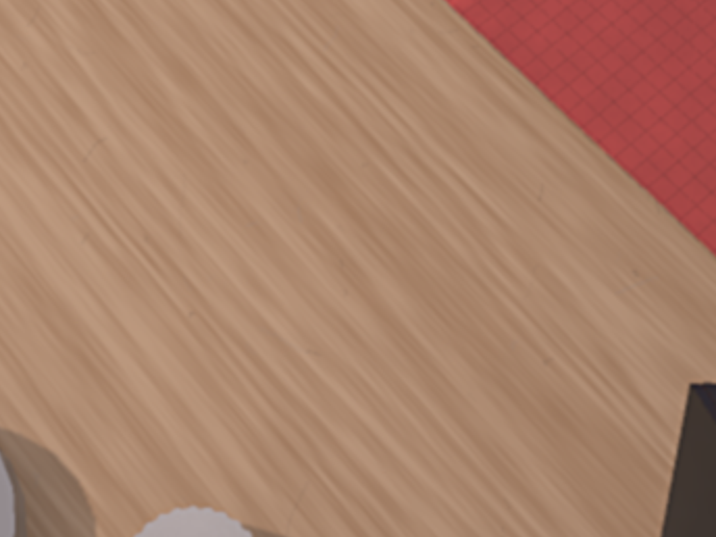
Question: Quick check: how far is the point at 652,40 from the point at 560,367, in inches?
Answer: 32.9 inches.

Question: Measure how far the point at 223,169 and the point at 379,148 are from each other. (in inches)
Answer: 2 inches.

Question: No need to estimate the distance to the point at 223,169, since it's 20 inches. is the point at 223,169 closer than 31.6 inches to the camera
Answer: Yes.

